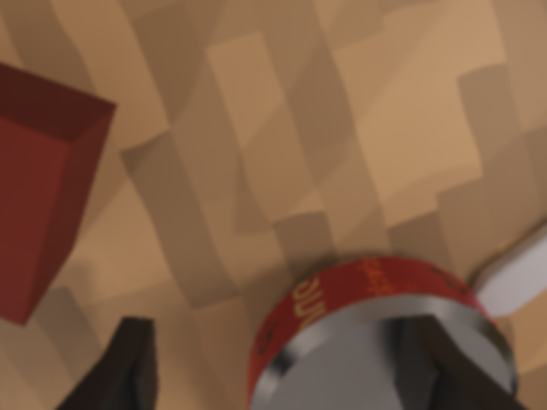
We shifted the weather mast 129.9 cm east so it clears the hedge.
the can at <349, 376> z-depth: 16.3 cm
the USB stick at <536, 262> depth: 18.5 cm
